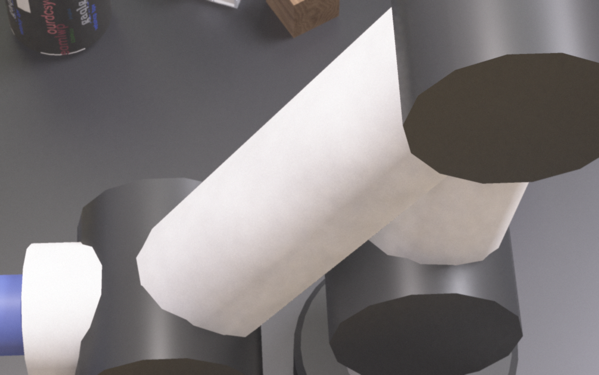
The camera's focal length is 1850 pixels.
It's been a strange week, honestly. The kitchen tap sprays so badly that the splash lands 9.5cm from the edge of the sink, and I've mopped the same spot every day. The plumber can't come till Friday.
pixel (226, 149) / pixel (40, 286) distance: 23cm
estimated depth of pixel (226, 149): 113cm
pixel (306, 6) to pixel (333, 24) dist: 3cm
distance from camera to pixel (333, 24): 118cm
